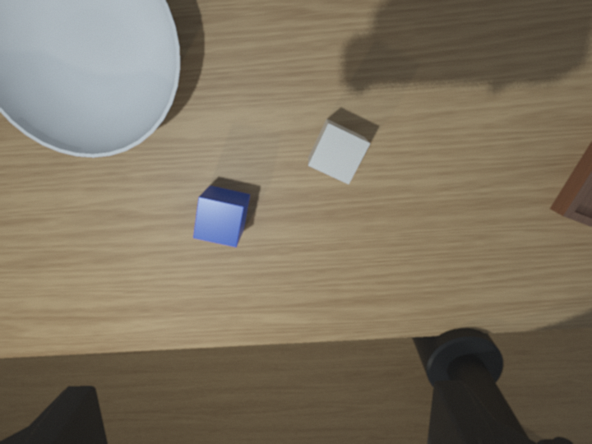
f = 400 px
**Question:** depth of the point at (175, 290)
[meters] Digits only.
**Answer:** 0.47

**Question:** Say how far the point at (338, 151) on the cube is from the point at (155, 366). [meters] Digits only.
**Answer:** 1.565

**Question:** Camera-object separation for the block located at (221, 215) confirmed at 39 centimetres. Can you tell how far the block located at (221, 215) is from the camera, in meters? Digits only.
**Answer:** 0.39

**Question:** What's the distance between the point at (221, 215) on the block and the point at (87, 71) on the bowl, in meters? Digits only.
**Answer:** 0.191

